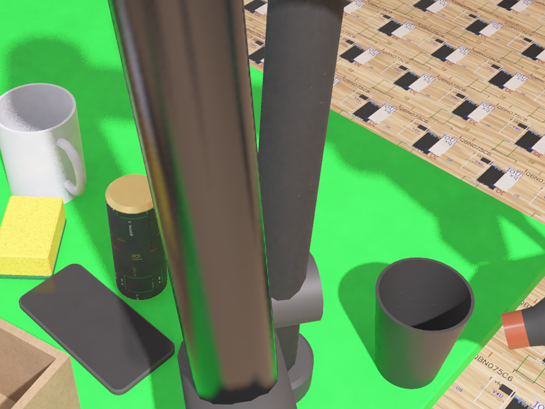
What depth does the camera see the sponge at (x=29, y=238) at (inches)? 34.4 inches.
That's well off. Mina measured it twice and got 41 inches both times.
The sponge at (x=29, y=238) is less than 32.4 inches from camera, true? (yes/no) No.
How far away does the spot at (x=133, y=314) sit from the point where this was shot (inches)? 39.7 inches.
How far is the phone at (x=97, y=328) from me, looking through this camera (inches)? 39 inches.
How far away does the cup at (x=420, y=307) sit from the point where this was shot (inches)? 38.6 inches.
